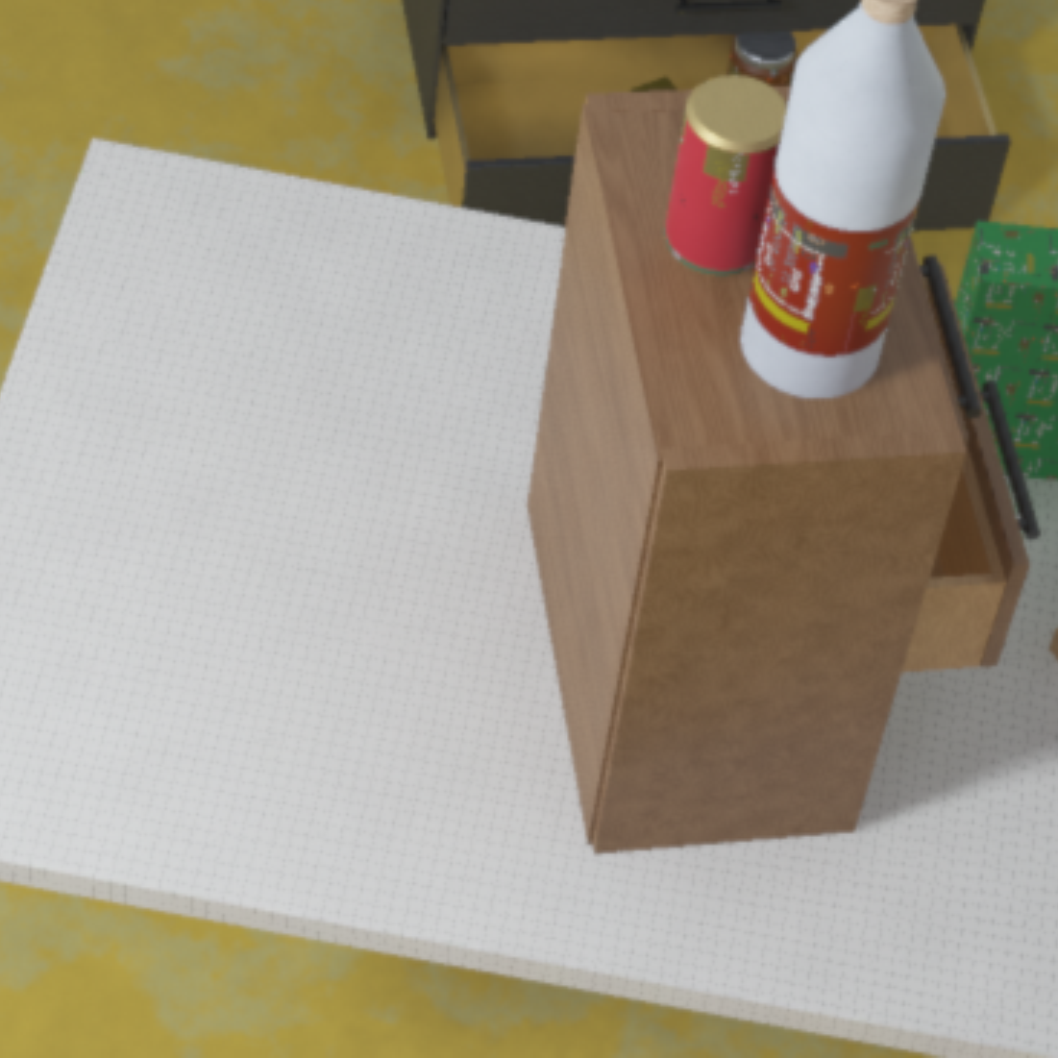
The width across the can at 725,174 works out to 6 cm.
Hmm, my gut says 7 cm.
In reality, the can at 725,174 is 6 cm wide.
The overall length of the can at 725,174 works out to 13 cm.
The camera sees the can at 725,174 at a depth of 211 cm.
